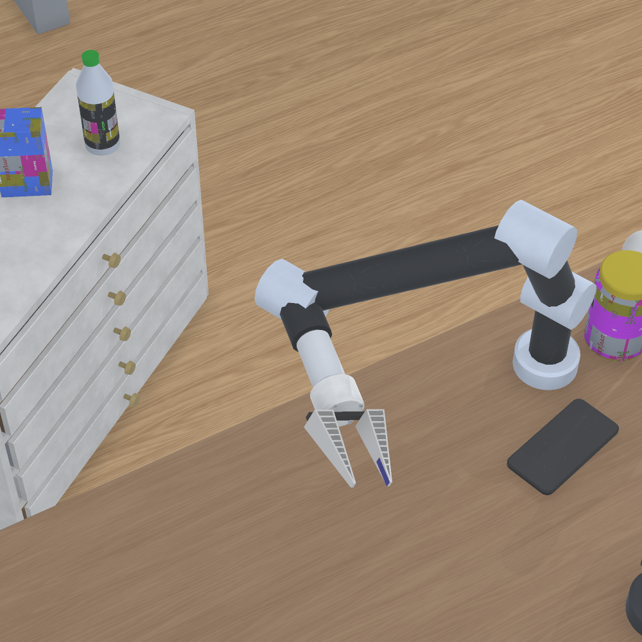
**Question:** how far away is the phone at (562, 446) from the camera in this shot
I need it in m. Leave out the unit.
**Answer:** 1.97

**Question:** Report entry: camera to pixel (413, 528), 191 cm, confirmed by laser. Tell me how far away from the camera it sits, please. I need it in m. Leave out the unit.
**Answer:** 1.91

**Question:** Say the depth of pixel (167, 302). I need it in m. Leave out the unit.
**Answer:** 3.06

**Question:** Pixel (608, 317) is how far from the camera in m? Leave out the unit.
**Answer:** 2.02

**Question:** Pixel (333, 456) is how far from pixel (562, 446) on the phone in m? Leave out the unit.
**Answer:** 0.39

